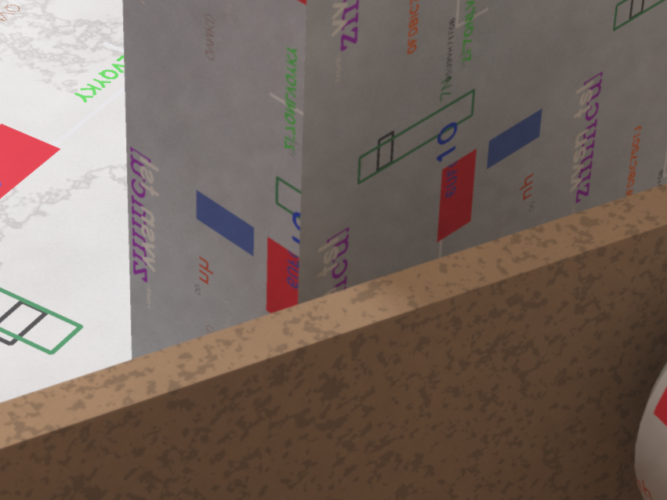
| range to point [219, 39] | 61.8 cm |
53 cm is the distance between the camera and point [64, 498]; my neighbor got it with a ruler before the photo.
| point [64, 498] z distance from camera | 53 cm |
